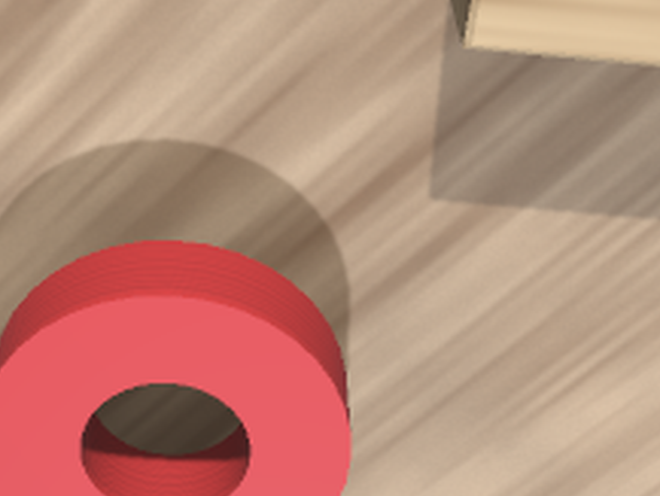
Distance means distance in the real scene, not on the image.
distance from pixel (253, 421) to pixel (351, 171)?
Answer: Approx. 5 centimeters
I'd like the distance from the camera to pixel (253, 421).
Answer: Approx. 29.6 centimeters
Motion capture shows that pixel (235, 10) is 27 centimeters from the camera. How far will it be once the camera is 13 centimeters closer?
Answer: 14 centimeters
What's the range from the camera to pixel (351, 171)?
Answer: Approx. 28.7 centimeters
